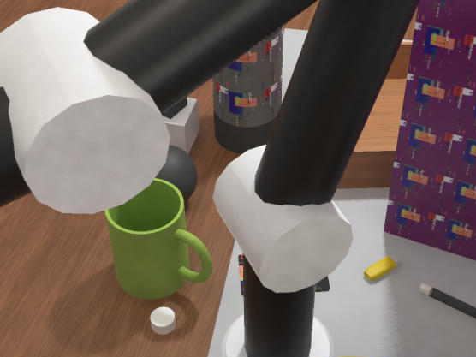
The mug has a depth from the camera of 78.7 centimeters.
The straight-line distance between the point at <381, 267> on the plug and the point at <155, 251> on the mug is 22.3 centimeters.
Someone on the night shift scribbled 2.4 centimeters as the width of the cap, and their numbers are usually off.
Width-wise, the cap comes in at 2.2 centimeters.
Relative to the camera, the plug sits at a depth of 85.4 centimeters.
